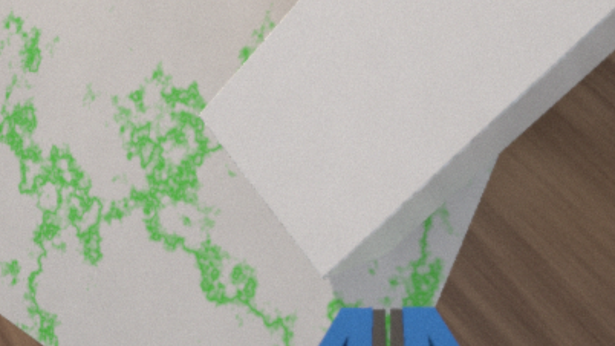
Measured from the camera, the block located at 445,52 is 0.106 metres away.
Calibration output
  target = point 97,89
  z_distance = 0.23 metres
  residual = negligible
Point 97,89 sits 0.23 metres from the camera.
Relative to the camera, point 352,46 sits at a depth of 0.126 metres.
